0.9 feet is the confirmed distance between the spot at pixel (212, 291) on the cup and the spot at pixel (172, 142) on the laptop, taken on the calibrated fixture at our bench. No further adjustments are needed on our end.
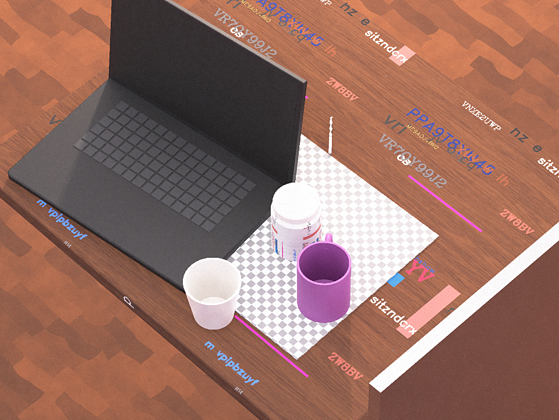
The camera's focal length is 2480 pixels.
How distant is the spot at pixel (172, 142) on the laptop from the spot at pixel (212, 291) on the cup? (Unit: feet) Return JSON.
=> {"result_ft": 0.9}
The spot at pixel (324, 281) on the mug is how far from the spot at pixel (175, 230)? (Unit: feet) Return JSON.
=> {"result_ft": 0.7}
